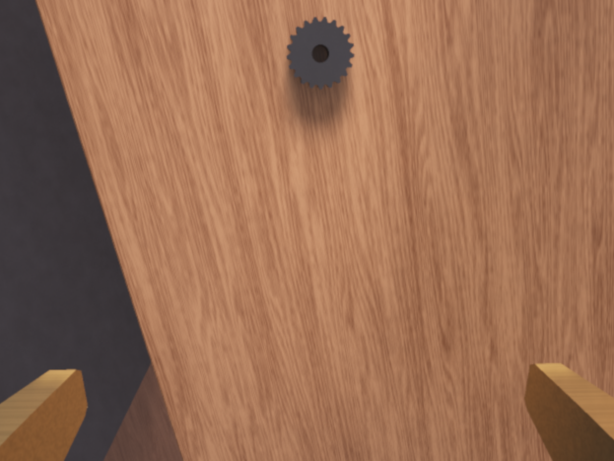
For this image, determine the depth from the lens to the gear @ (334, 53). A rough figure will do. around 13 inches
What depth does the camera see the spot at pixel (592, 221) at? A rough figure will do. around 16 inches
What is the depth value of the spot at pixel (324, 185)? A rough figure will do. around 15 inches
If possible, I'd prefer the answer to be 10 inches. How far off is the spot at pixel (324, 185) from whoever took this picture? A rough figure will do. around 15 inches
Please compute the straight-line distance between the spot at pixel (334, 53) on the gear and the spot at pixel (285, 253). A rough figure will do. around 6 inches
